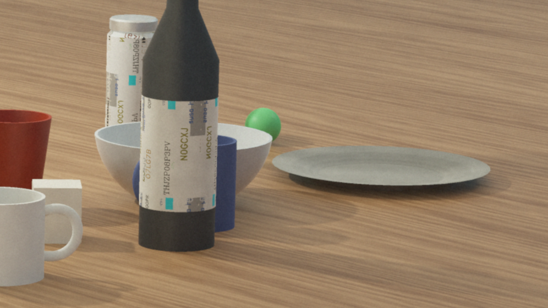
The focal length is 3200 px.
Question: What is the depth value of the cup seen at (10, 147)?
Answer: 3.29 m or so.

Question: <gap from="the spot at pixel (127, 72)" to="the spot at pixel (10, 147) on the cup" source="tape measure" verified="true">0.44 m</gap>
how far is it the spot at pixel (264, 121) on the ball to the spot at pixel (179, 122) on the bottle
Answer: It comes to 0.63 m.

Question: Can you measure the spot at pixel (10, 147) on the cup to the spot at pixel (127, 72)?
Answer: Based on your figure, 0.44 m.

